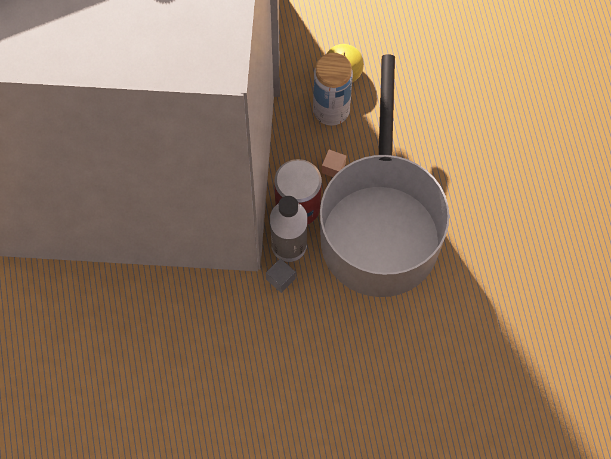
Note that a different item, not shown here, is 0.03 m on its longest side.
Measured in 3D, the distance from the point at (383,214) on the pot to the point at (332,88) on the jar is 0.22 m.
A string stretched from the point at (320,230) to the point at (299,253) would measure 0.06 m.
